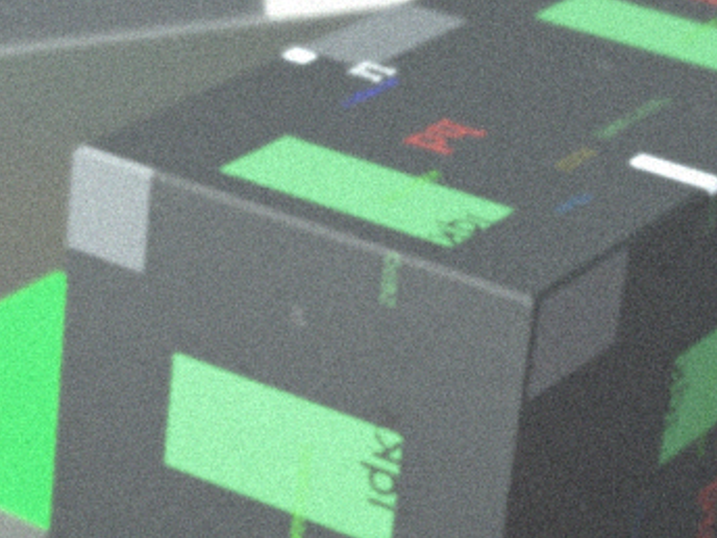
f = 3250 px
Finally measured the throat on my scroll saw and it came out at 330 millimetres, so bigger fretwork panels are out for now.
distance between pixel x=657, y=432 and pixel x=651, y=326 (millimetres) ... 19
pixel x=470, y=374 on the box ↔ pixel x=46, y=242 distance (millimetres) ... 261
